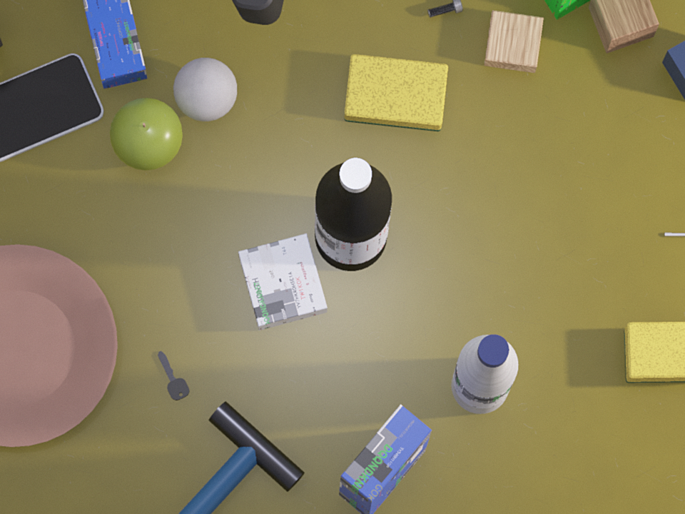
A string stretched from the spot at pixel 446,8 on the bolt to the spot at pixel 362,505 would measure 2 ft.
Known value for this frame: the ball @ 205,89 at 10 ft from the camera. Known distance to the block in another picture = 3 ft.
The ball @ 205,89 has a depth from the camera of 10 ft.
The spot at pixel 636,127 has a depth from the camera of 10 ft.
